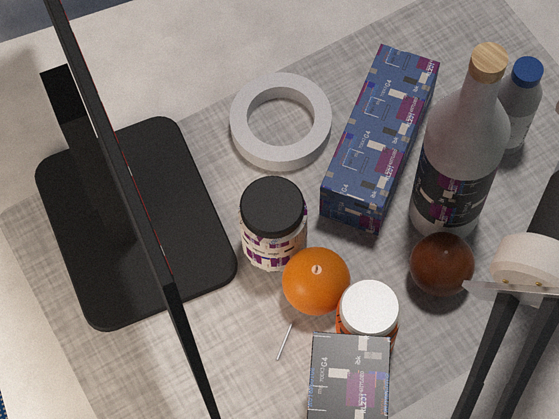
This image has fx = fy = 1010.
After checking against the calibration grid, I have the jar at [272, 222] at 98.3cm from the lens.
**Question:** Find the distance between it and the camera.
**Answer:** 98.3cm

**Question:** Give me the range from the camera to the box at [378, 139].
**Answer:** 105.5cm

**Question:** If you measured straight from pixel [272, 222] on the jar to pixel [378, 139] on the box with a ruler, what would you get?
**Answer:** 15.7cm

